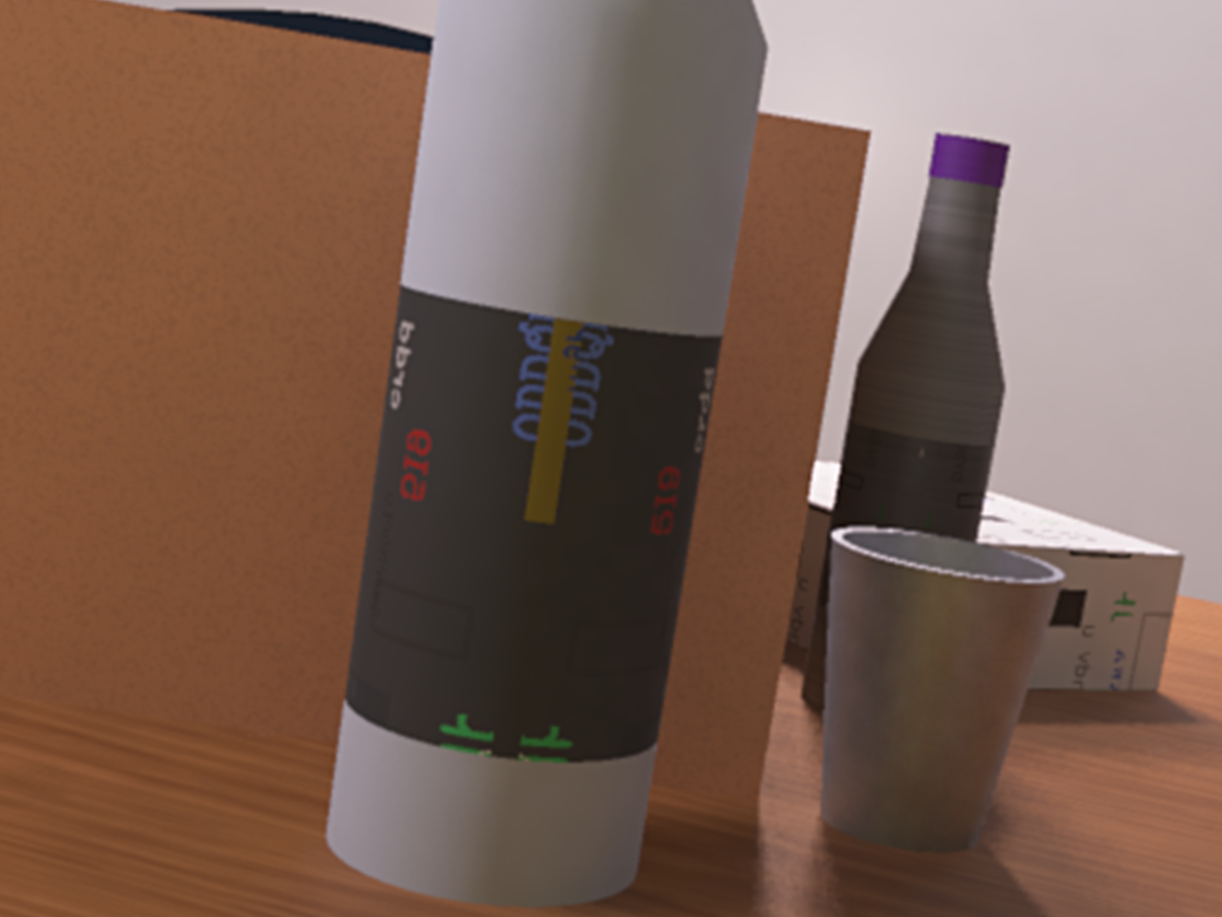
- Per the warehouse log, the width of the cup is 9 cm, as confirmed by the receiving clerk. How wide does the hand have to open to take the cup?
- 9 cm
